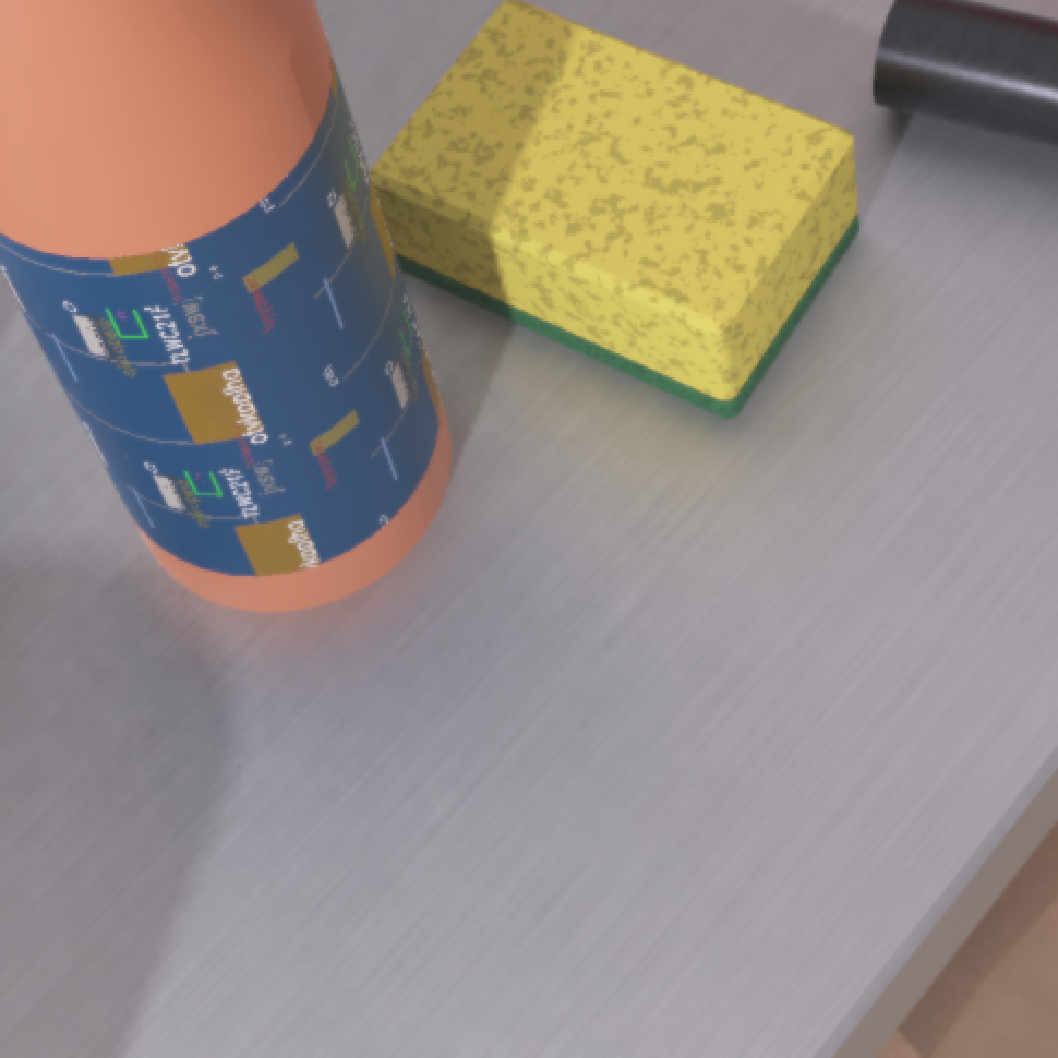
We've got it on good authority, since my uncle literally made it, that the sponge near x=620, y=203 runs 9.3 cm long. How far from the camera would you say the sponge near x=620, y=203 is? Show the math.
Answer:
Physical size ≈ 9.3 cm, as given
Endpoints: (420, 107), (819, 289)
Apparent size = √((819 - 420)² + (289 - 107)²) = 439 px
Focal length ≈ 2580 px
Distance = focal length · physical size / apparent size = 2580 · 9.3 / 439 = 54.7 cm
